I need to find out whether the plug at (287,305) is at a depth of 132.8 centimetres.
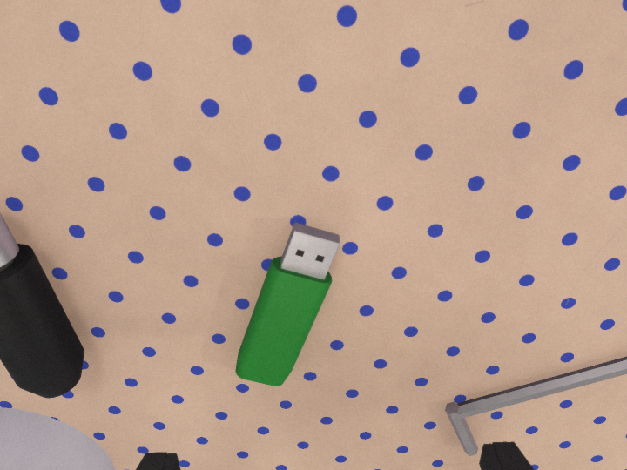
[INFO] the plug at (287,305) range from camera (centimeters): 13.5
